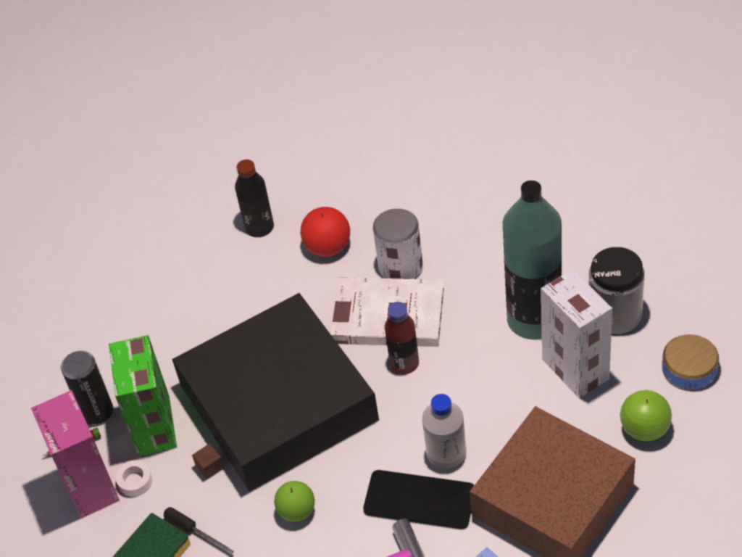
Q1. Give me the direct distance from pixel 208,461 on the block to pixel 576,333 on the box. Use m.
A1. Approx. 0.58 metres.

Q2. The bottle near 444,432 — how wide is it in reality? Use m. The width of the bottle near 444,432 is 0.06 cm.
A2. About 0.06 metres, going by the photo. Is 0.06 cm a typo?

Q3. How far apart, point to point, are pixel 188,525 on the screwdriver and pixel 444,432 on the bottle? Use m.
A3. Approx. 0.4 metres.

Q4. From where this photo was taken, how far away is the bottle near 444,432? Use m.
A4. Approx. 2.29 metres.

